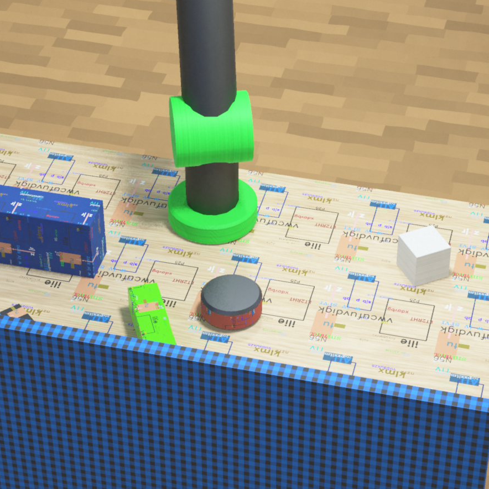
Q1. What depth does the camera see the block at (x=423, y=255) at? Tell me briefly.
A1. The block at (x=423, y=255) is at a depth of 2.26 metres.

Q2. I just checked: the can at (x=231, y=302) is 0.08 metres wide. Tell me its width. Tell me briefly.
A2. Measured across, the can at (x=231, y=302) comes to 0.08 metres.

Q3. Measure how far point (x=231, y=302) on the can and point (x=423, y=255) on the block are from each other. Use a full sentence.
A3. Measured in 3D, the distance from point (x=231, y=302) on the can to point (x=423, y=255) on the block is 0.27 metres.

